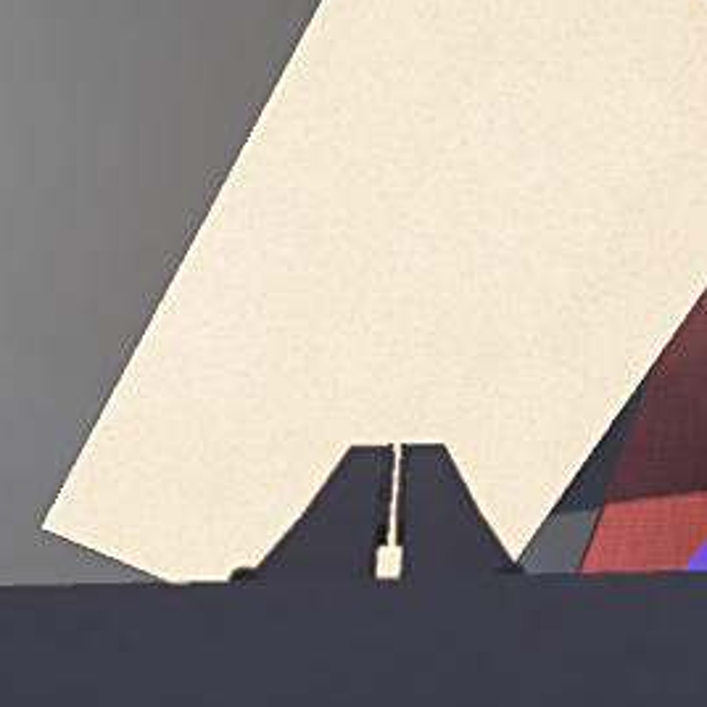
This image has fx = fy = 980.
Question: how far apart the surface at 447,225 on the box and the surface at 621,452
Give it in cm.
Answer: roughly 15.8 cm

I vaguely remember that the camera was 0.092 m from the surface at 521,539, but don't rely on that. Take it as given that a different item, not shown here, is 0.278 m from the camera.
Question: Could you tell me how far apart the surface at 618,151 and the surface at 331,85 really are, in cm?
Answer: I get 7.5 cm.

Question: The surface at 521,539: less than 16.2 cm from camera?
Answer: no

